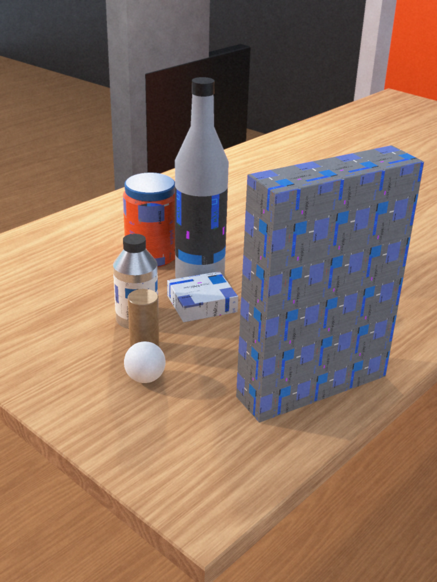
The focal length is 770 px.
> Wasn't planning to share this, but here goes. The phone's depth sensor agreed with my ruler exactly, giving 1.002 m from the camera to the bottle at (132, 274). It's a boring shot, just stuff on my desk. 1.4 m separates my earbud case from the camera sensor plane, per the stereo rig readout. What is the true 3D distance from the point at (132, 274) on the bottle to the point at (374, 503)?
Straight line: 1.262 m.
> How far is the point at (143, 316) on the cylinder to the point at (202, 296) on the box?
Straight line: 0.135 m.
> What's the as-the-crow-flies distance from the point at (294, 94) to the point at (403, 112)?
Straight line: 2.309 m.
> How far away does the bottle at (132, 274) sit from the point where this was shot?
Depth: 1.002 m.
